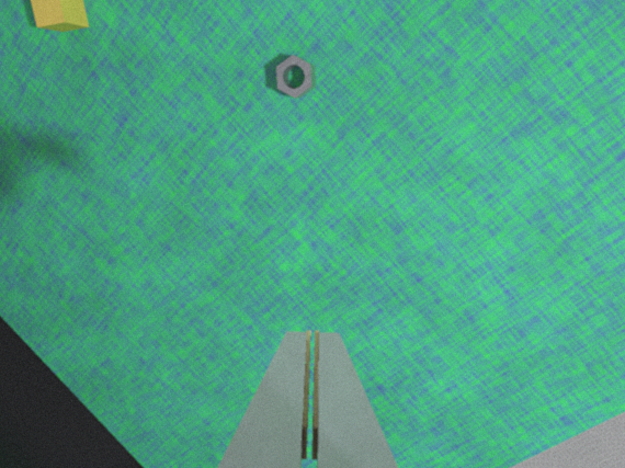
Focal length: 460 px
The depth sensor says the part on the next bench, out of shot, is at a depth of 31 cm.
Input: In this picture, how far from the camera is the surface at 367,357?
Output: 39.7 cm
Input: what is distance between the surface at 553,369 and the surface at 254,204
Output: 27 cm
